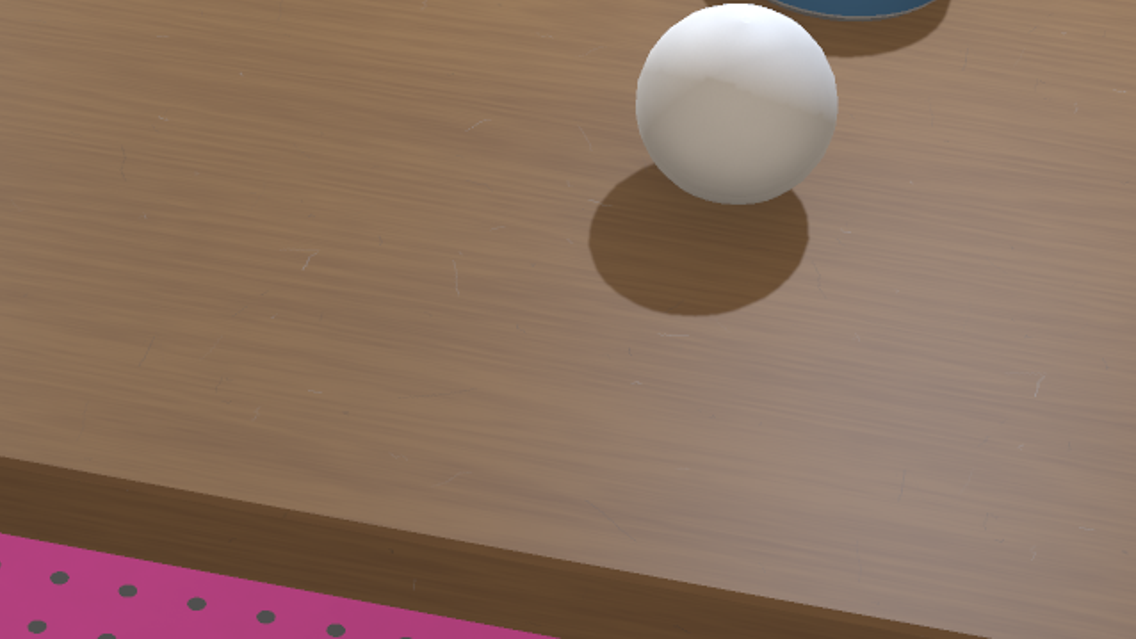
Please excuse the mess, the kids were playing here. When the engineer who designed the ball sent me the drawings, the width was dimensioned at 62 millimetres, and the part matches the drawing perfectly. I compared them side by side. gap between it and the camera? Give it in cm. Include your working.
Physical span ~ 6.2 cm (as stated)
Edges: (666, 174), (807, 33)
Apparent span = sqrt((807 - 666)**2 + (174 - 33)**2) = 199 px
Focal length ~ 3190 px
Distance = focal length * physical span / apparent span = 3190 * 6.2 / 199 = 99.4 cm
